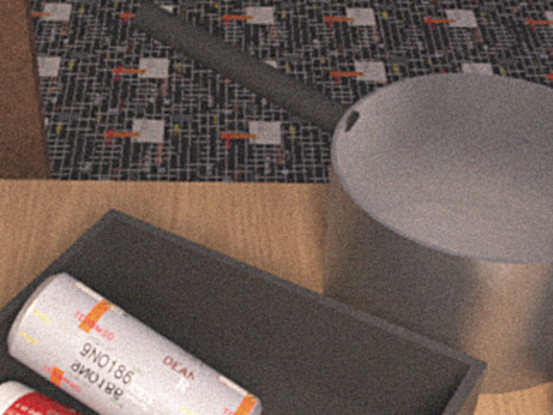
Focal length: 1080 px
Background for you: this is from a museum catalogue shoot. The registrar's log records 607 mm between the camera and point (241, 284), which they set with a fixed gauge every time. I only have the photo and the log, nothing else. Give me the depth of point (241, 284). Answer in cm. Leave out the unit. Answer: 60.7
